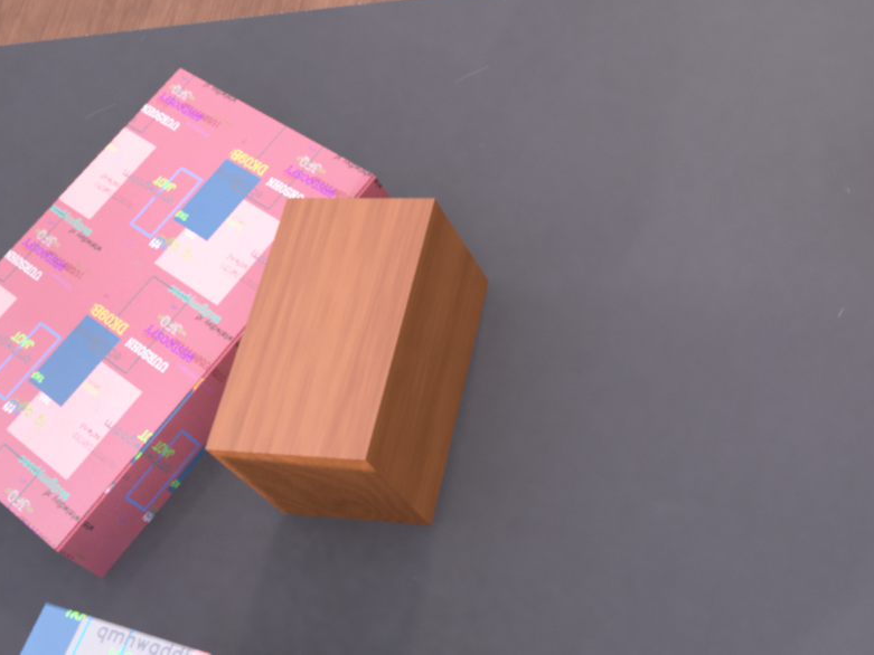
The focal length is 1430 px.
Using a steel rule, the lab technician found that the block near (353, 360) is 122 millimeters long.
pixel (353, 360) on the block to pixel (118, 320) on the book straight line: 135 millimeters
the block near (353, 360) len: 122 millimeters
